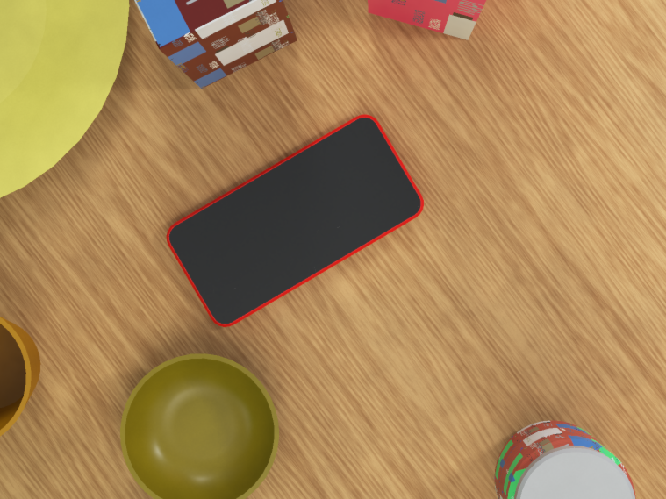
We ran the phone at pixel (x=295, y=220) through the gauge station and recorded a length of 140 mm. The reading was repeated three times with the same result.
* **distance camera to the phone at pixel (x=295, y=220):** 902 mm
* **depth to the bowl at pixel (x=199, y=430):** 900 mm
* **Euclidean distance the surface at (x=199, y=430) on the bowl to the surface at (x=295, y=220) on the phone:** 133 mm
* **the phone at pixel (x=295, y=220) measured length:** 140 mm
